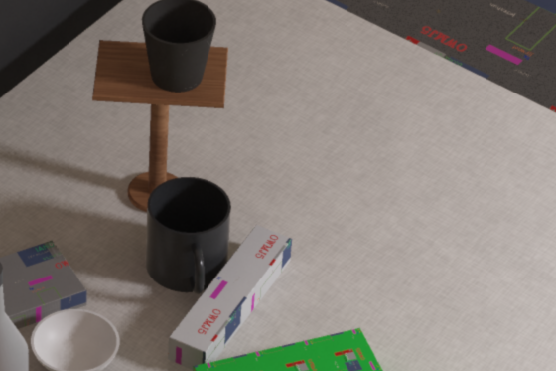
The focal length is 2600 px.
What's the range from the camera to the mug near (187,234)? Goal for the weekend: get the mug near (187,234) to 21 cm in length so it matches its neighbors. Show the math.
Physical size ≈ 12.7 cm
Opposite edges: (186, 291), (190, 177)
Size in pixels = √((190 − 186)² + (291 − 177)²) = 114 px
Depth = focal length × physical size ÷ size in pixels = 2600 × 12.7 ÷ 114 = 289.6 cm
